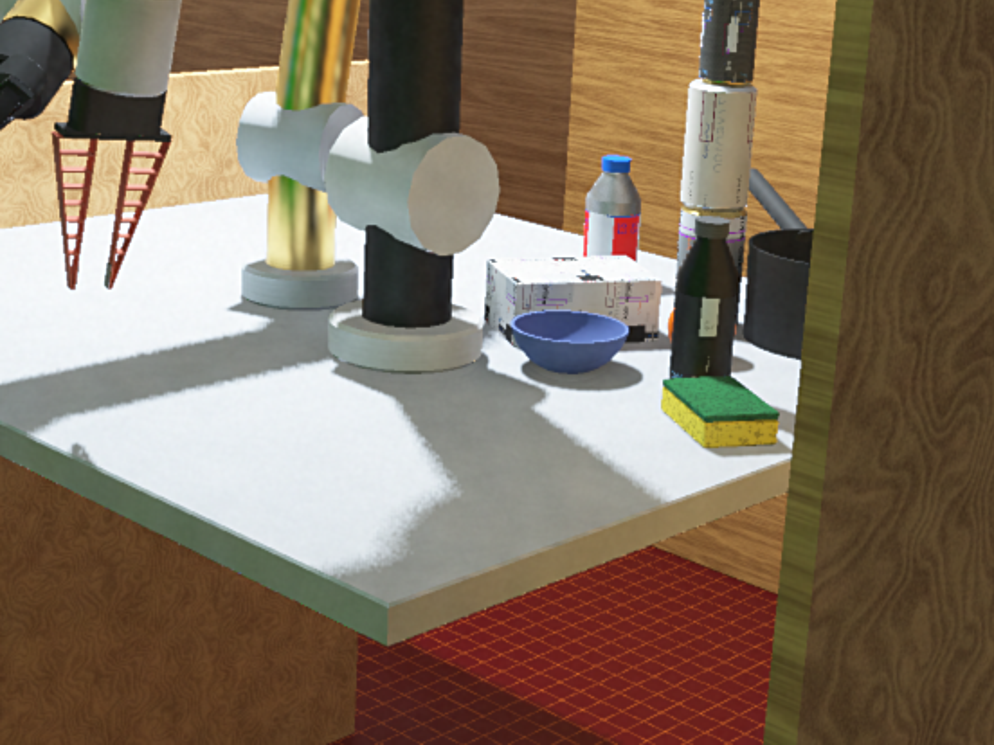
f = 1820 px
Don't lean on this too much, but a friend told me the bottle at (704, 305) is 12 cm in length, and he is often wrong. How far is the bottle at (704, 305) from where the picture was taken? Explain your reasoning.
Physical size: about 14.1 cm
Opposite edges: (699, 377), (712, 216)
Size in pixels = sqrt((712 - 699)^2 + (377 - 216)^2) = 162 px
Distance from the camera = focal length * physical size / size in pixels = 1820 * 14.1 / 162 = 158.4 cm
